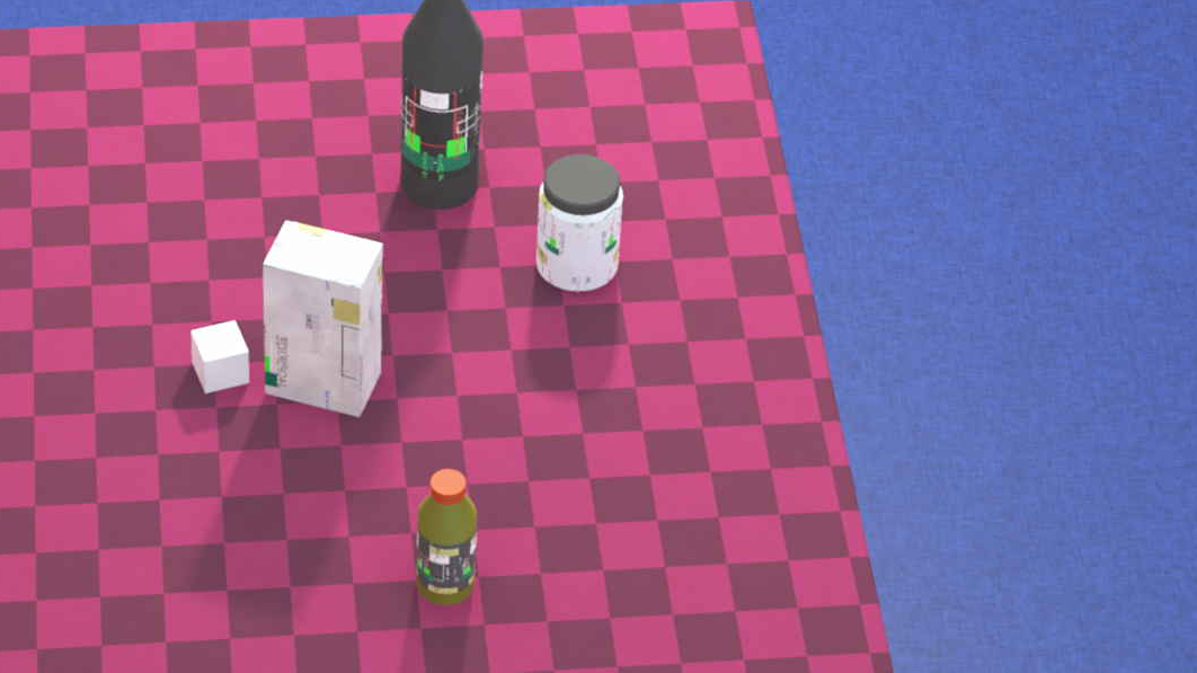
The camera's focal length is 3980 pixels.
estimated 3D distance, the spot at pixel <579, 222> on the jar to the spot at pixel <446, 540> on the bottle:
1.3 ft
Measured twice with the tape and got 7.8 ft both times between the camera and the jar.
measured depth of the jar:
7.8 ft
